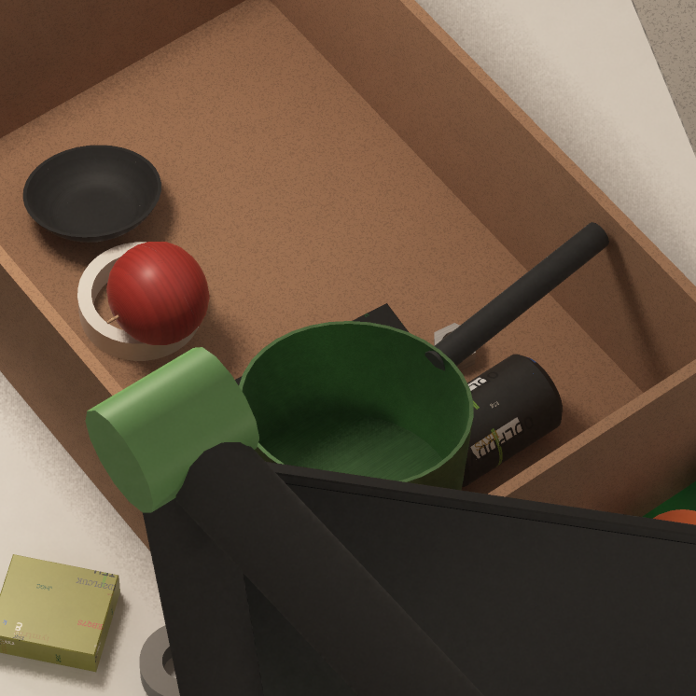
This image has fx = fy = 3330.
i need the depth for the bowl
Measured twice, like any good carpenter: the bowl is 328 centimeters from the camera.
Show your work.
Distance from the camera = 328.0 cm (your figure)
No estimate is needed, so the answer is 328.0 cm.
